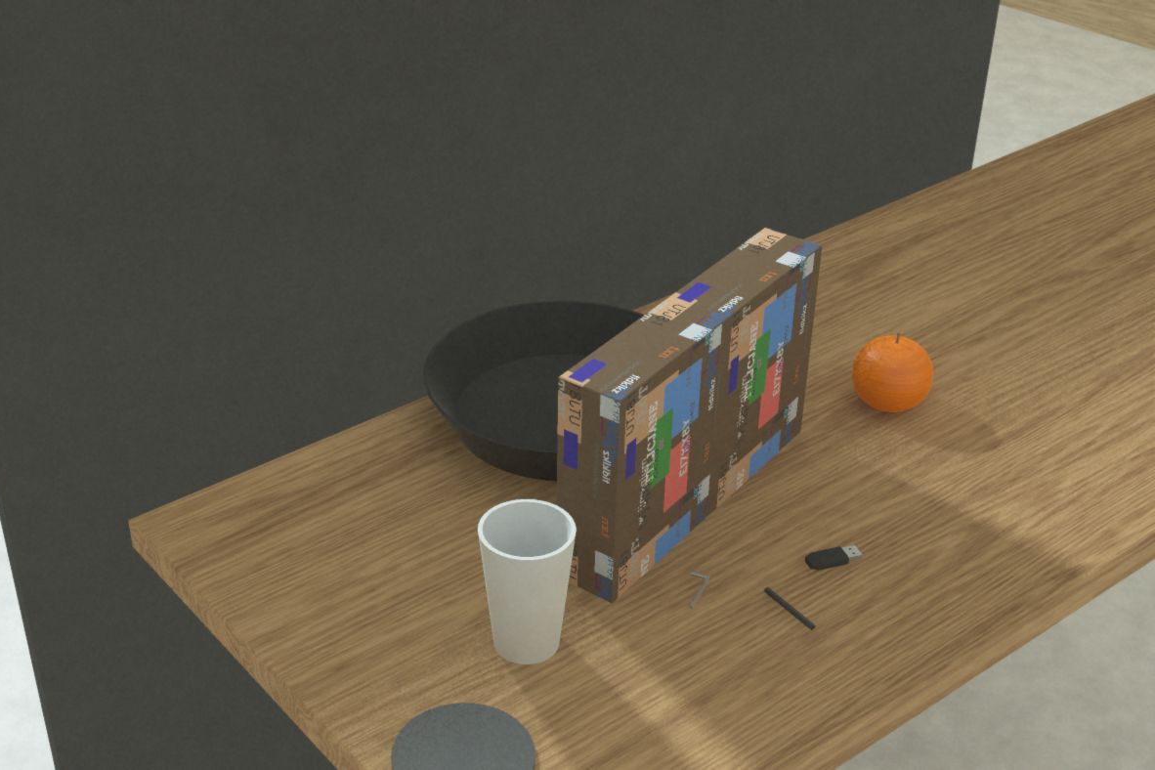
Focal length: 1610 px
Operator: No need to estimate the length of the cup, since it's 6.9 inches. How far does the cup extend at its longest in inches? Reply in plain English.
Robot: It's 6.9 inches.
